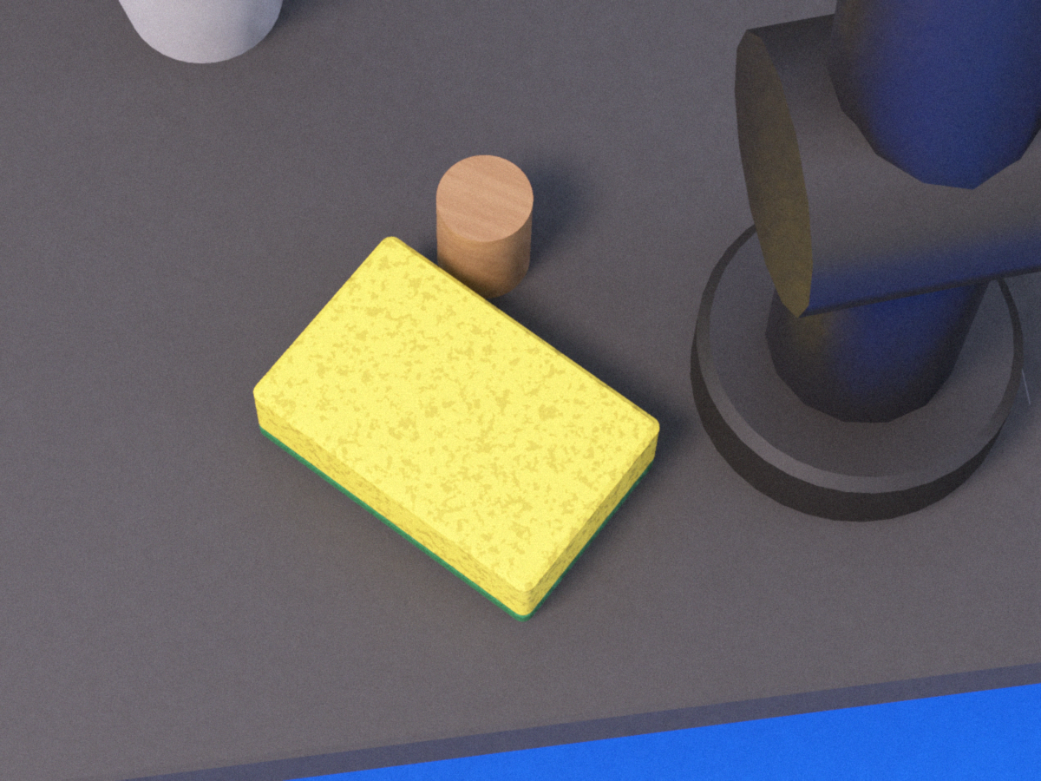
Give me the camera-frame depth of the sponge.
The depth is 899 millimeters.
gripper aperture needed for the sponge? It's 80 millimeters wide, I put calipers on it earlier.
It's 80 millimeters.
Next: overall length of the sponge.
It's 118 millimeters long.
